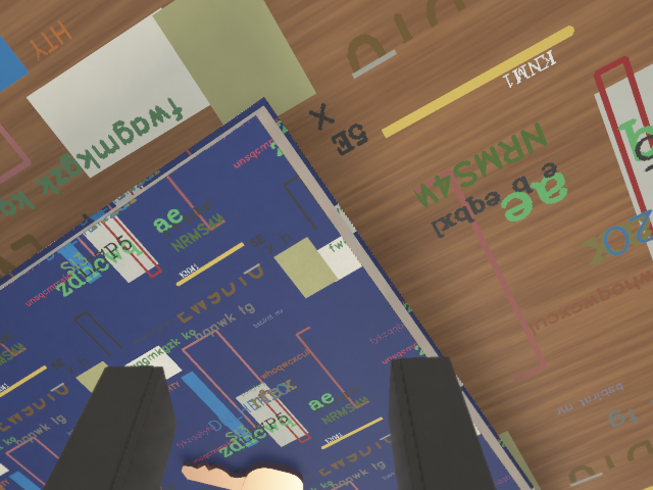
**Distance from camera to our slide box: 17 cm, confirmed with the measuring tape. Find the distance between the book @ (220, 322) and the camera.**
Approximately 17.6 cm.

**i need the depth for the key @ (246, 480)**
The key @ (246, 480) sits about 20.1 cm away.

